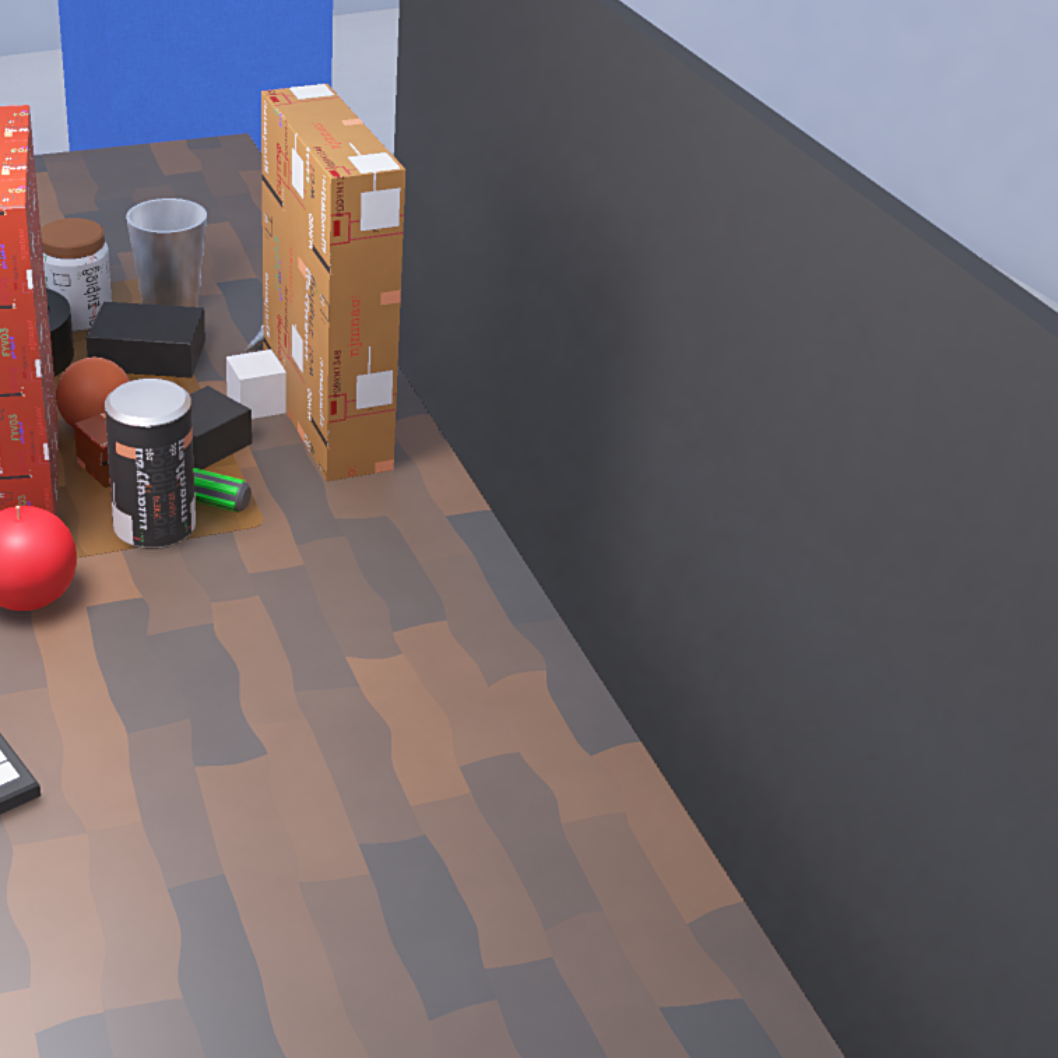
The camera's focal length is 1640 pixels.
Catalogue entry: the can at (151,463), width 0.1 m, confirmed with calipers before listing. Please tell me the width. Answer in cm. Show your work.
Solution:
Actual size ≈ 10.0 cm (given)
Answer: 10.0 cm
